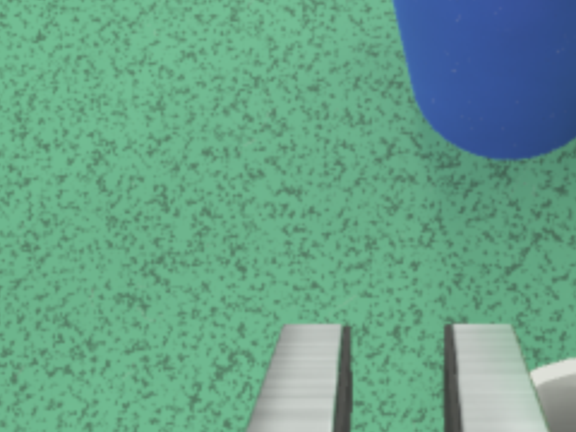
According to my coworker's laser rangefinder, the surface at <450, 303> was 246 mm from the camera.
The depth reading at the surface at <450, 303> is 246 mm.
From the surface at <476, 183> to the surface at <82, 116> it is 119 mm.
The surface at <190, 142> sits 280 mm from the camera.
